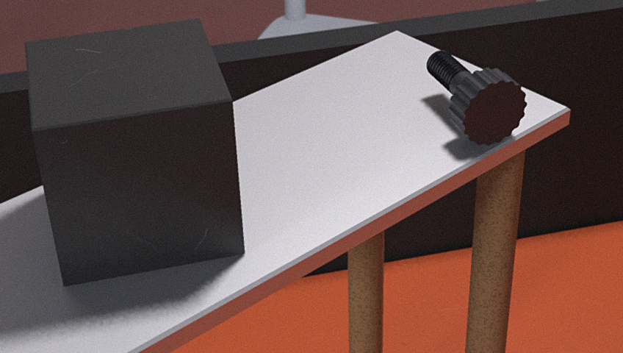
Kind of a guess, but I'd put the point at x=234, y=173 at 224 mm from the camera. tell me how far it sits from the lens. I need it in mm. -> ~291 mm
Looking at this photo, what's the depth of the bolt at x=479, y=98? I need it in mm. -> ~340 mm
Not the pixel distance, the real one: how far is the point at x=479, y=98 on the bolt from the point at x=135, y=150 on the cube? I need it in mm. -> ~119 mm
